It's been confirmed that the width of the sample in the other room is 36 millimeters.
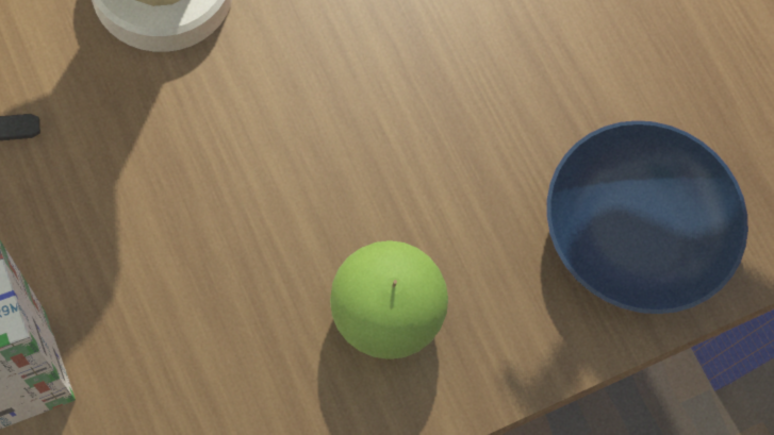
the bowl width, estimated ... 143 millimeters
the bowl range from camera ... 993 millimeters
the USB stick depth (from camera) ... 992 millimeters
